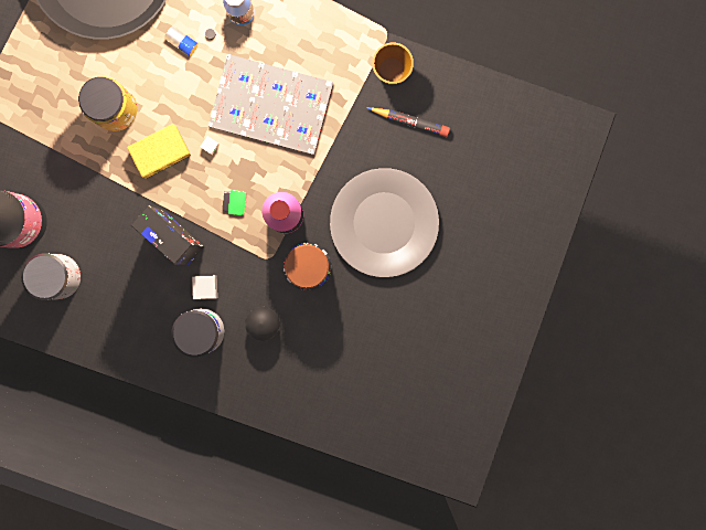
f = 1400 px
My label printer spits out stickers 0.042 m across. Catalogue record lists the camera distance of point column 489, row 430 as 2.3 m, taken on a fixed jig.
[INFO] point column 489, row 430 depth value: 2.3 m
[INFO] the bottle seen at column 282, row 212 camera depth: 2.1 m
